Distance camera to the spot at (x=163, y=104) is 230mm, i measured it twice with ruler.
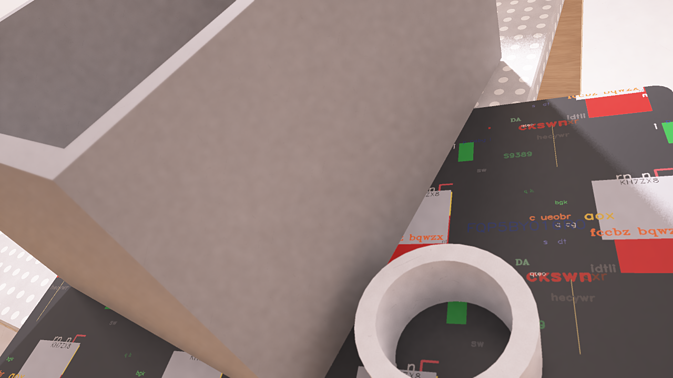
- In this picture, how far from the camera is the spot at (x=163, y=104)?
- 230mm
